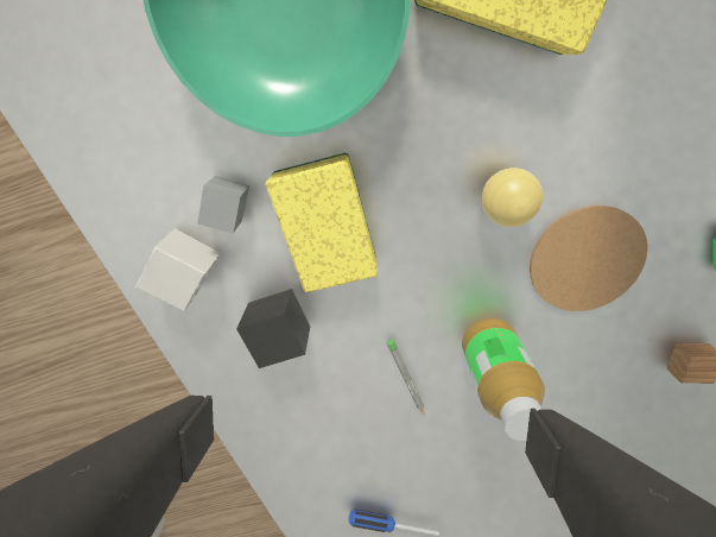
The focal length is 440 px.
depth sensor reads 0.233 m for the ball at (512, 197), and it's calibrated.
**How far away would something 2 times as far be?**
0.466 m

